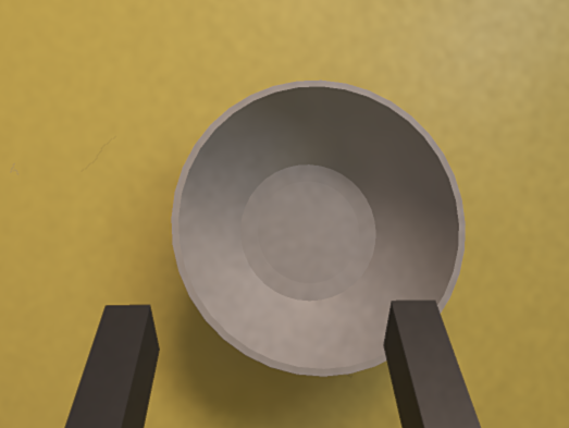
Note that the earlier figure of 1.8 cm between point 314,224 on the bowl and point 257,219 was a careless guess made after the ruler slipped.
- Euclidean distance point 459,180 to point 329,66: 9.5 cm.
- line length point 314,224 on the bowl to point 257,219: 3 cm.
